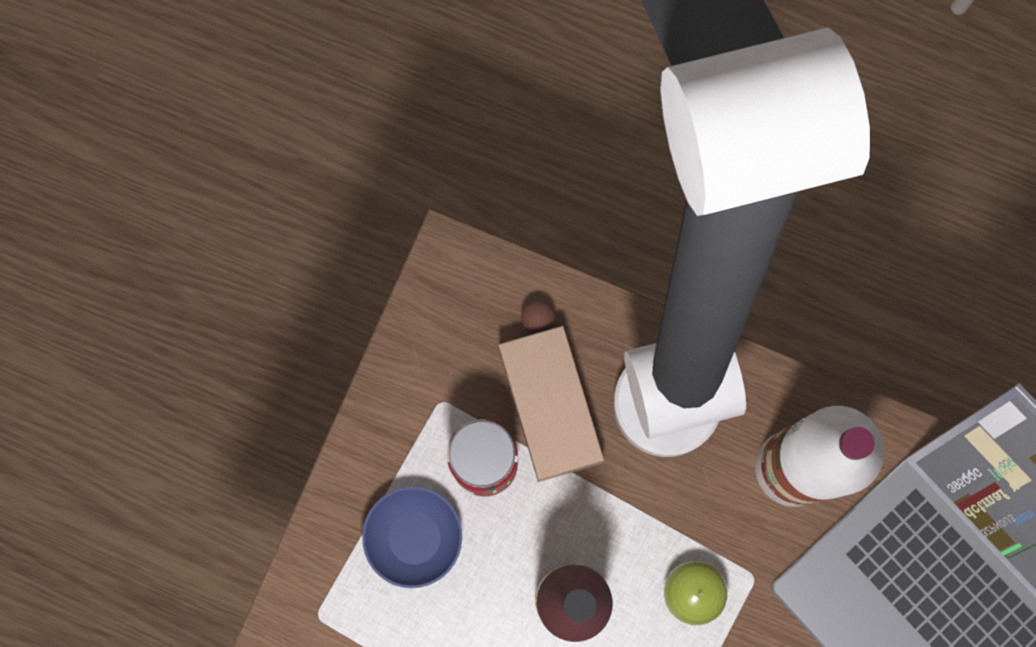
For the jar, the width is 0.07 m.
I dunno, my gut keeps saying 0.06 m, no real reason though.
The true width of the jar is 0.07 m.
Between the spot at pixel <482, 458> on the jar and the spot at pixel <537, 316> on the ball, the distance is 0.21 m.
